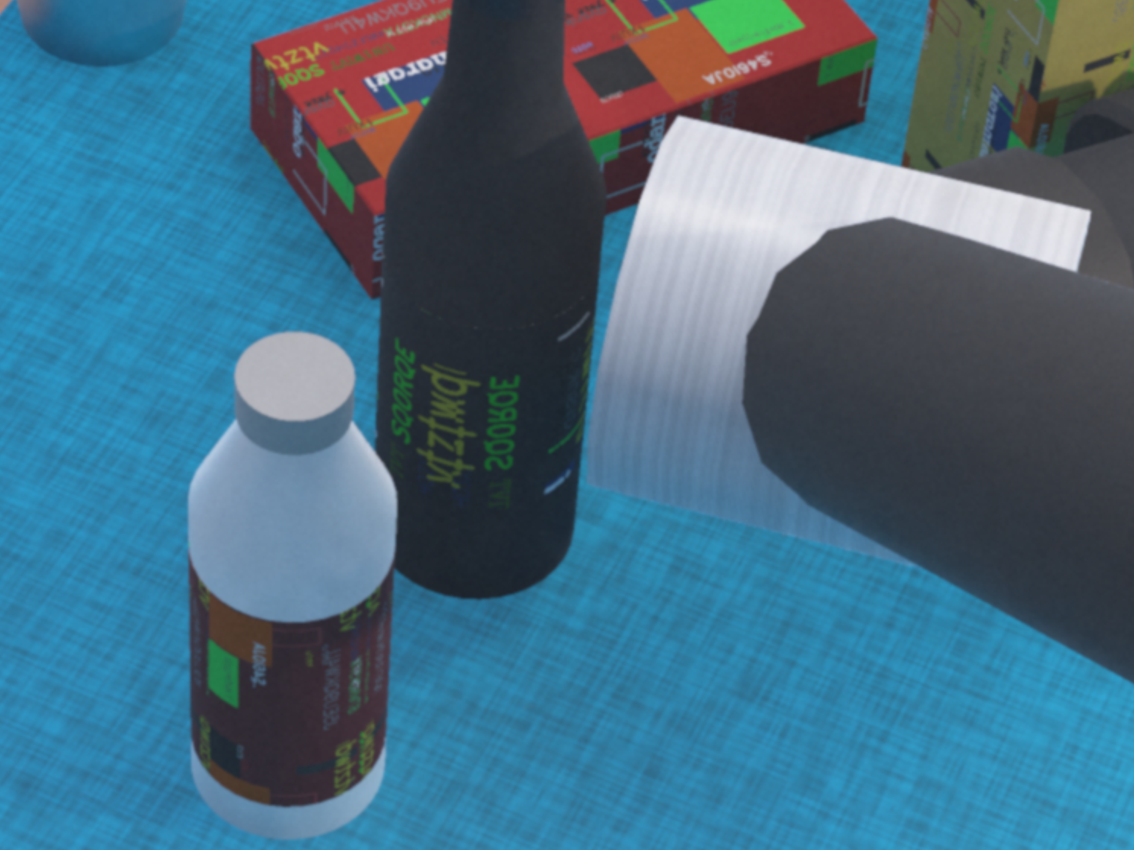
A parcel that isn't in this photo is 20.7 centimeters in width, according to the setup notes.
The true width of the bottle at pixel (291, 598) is 5.3 centimeters.
